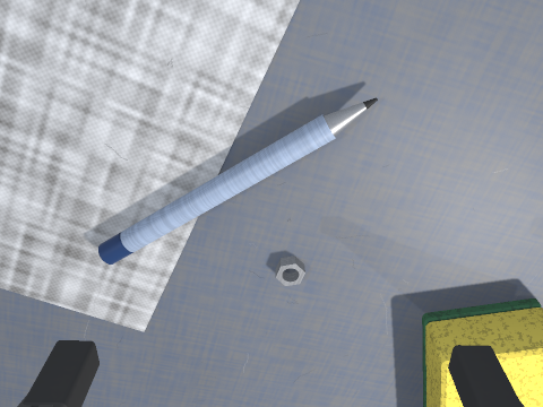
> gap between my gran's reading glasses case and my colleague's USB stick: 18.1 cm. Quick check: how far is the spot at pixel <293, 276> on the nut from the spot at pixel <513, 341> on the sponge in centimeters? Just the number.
11.1
